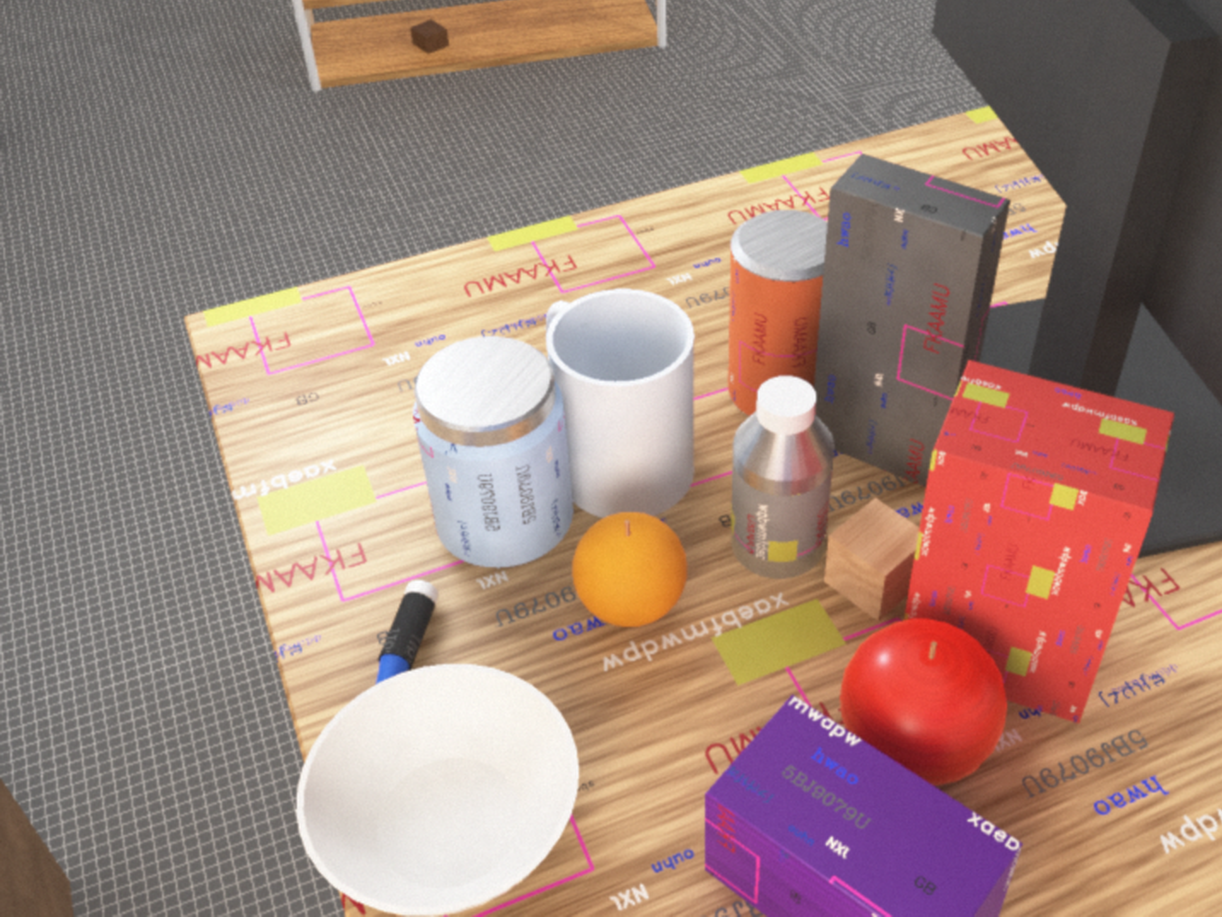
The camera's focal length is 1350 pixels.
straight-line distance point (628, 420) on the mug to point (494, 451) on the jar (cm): 7.8
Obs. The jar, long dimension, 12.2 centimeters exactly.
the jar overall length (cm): 12.2
